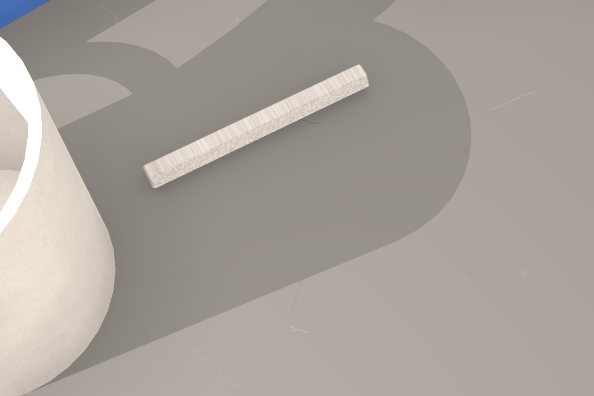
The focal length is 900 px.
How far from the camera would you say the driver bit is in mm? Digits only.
289
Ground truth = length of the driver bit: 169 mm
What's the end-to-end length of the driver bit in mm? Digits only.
169
